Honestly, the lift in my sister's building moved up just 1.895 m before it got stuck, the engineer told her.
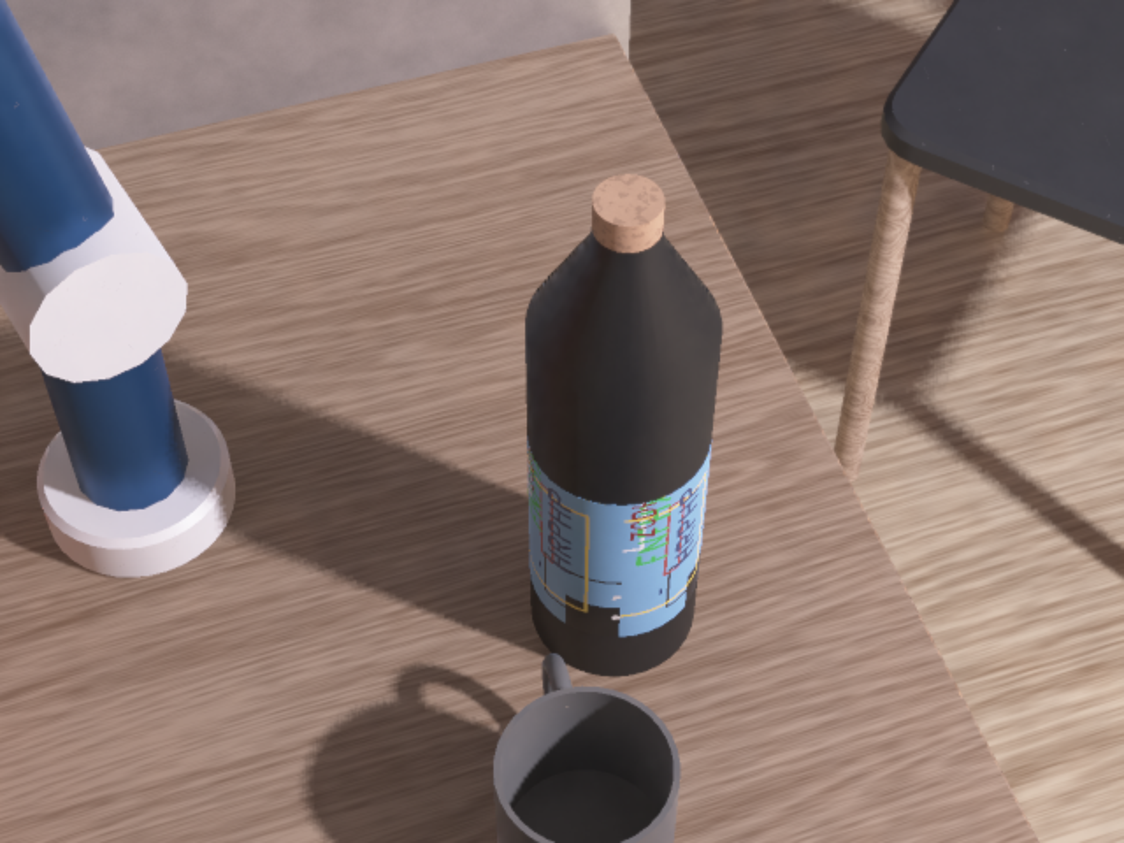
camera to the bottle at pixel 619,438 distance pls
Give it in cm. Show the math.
Physical size ≈ 8.4 cm
Endpoints: (527, 425), (712, 425)
Size in the image = 712 - 527 = 185 px
Focal length ≈ 1960 px
Distance from the camera = focal length × physical size / size in the image = 1960 × 8.4 / 185 = 89.0 cm
